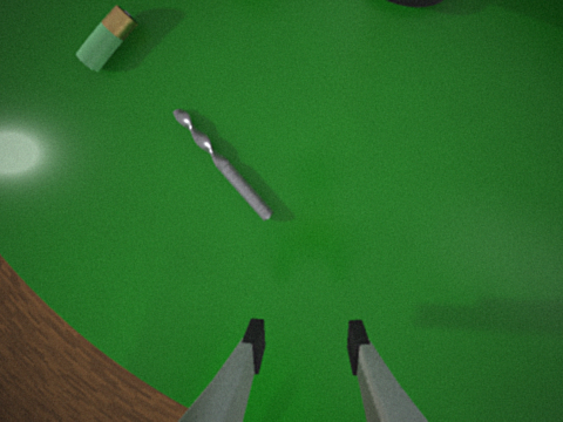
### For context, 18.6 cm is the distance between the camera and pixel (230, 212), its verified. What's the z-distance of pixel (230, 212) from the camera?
18.6 cm

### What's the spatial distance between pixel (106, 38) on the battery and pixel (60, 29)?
~8.5 cm

